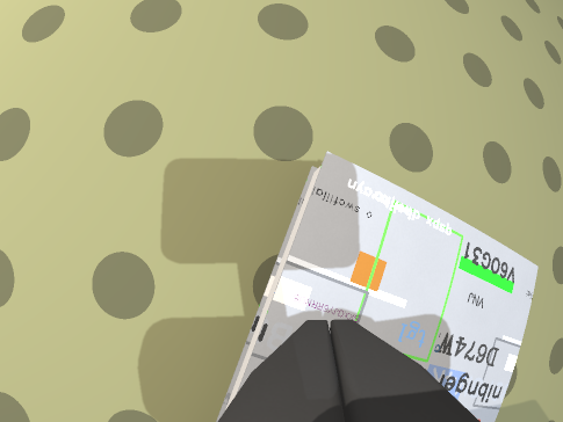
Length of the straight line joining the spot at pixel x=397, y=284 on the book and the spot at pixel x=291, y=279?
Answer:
0.037 metres.
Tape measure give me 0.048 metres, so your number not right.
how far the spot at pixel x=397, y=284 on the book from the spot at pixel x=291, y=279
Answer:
0.048 metres.
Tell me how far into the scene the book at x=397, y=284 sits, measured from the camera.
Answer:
0.138 metres.
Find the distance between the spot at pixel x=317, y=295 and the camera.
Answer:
0.13 metres.
